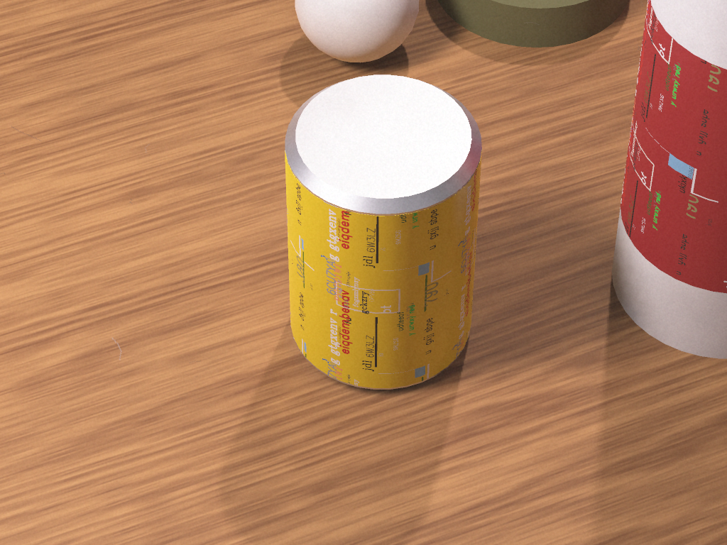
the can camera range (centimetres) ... 79
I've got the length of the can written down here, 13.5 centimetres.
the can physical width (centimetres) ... 7.7
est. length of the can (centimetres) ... 13.5
